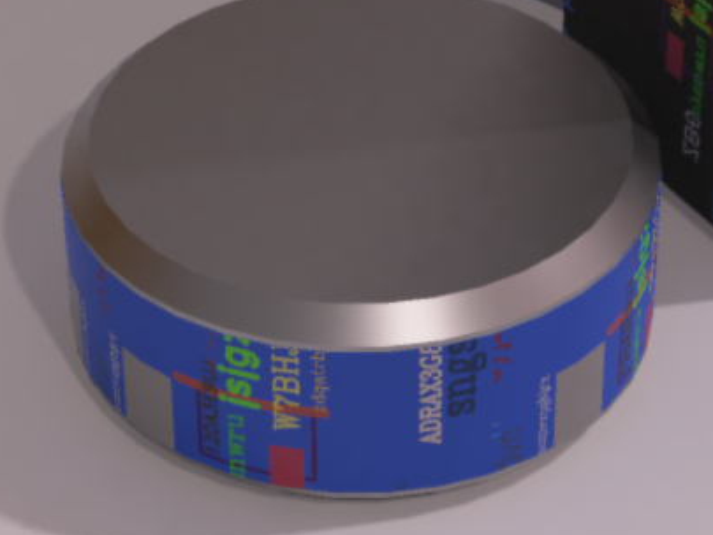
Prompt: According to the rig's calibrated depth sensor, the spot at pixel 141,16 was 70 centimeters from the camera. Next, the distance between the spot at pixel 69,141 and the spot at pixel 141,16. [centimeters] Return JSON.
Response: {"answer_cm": 10.6}

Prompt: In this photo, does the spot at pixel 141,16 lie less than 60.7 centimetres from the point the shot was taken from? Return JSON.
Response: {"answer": false}

